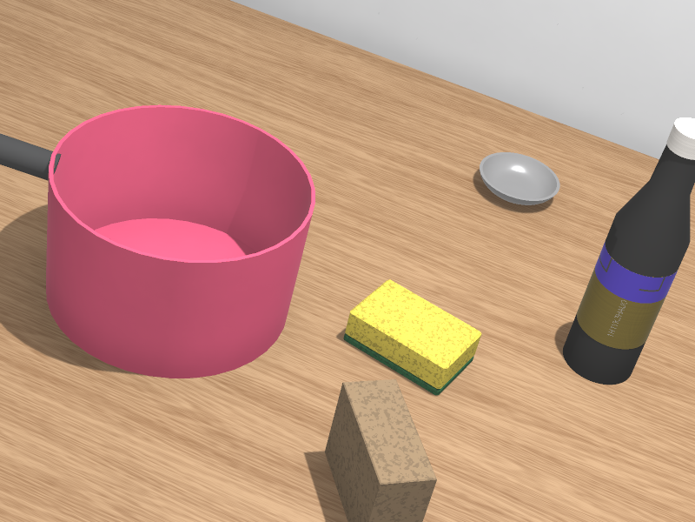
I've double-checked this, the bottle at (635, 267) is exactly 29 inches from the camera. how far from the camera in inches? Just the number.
29
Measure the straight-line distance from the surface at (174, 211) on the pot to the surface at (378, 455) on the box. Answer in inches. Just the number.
10.5
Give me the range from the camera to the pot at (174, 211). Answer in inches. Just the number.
32.6
